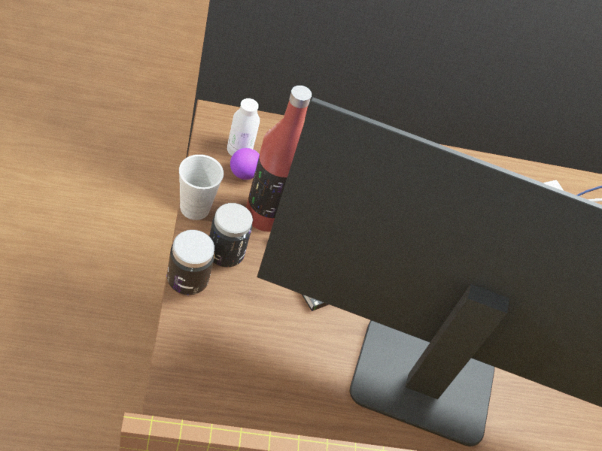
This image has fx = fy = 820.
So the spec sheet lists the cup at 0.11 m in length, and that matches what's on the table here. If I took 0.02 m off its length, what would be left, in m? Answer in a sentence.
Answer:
It works out to 0.09 m.
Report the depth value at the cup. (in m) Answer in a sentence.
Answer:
That's 1.39 m.
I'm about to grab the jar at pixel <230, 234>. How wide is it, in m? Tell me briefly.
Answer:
0.06 m
